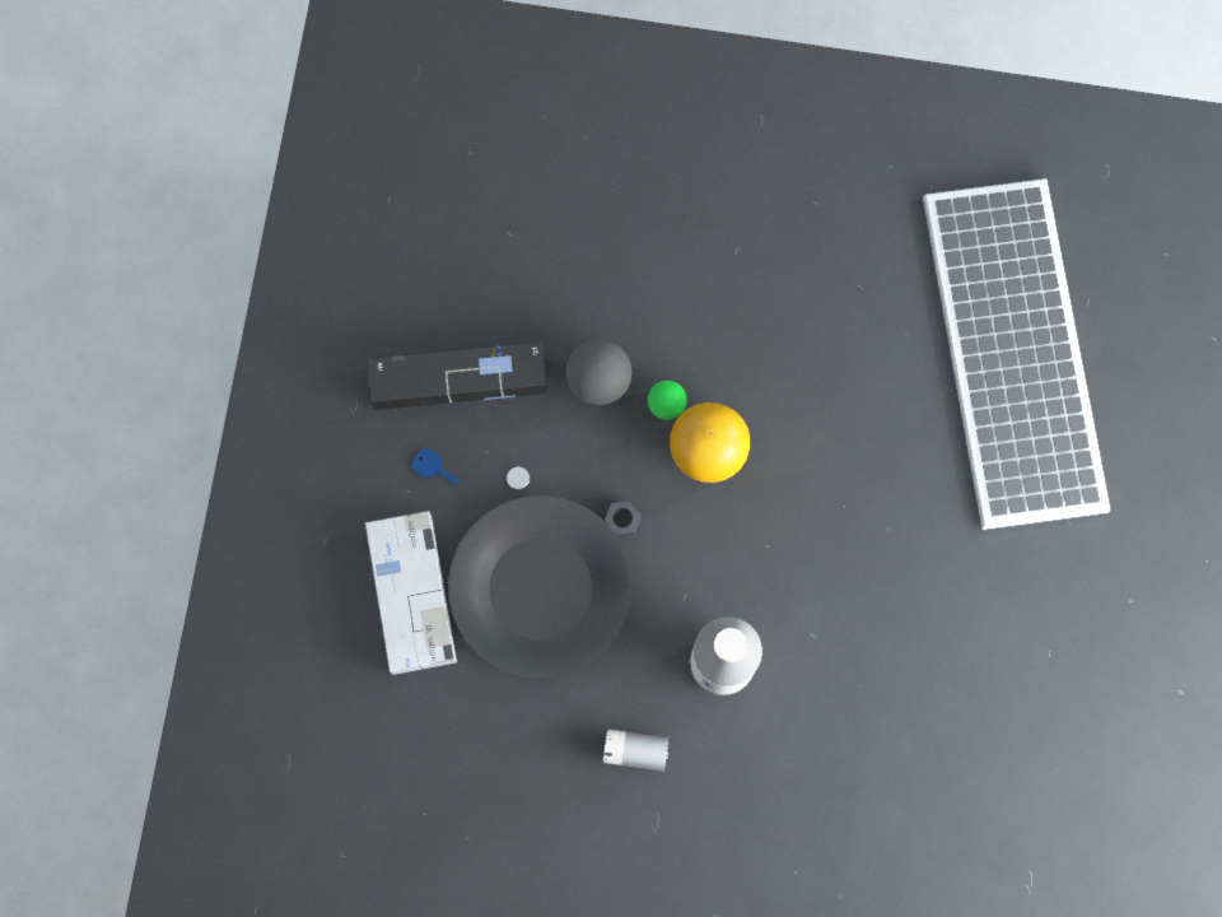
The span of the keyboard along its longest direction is 0.36 m.
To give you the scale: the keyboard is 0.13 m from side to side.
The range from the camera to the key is 2.02 m.
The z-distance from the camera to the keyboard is 2.02 m.
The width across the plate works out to 0.18 m.
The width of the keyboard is 0.13 m.
